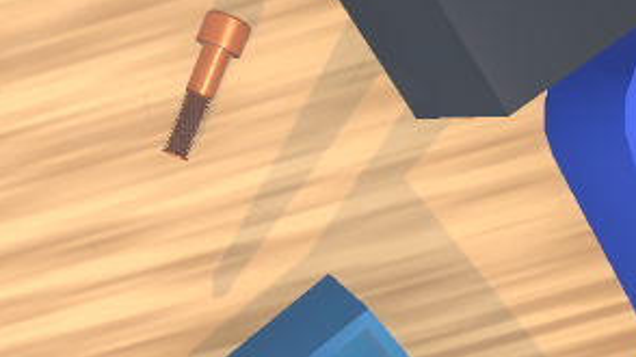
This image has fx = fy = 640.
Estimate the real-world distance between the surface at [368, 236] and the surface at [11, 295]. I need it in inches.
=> 4 inches.
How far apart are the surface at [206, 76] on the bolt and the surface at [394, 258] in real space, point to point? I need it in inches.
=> 2.9 inches.
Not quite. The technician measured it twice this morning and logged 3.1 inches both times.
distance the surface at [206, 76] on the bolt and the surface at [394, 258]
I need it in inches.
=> 3.1 inches.
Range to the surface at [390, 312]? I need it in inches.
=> 7.9 inches.
